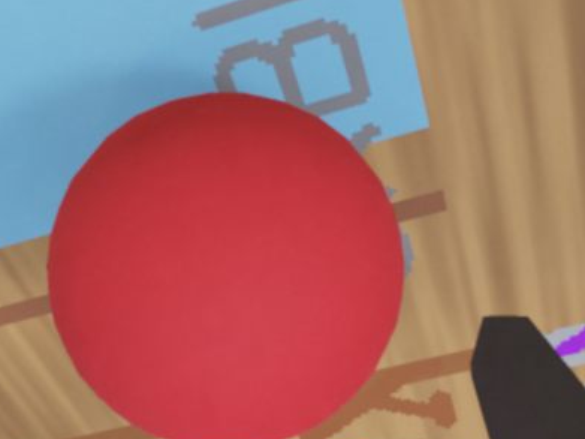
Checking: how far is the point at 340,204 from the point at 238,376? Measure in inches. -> My estimate is 0.7 inches.
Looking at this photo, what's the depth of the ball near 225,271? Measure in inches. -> 2.7 inches or so.
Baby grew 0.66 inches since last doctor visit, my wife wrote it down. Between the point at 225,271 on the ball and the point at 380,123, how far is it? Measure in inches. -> approx 1.6 inches
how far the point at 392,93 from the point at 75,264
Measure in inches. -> roughly 1.8 inches
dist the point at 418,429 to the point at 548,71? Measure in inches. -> Roughly 2.8 inches in a straight line.
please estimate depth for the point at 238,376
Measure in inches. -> Depth: 2.8 inches.
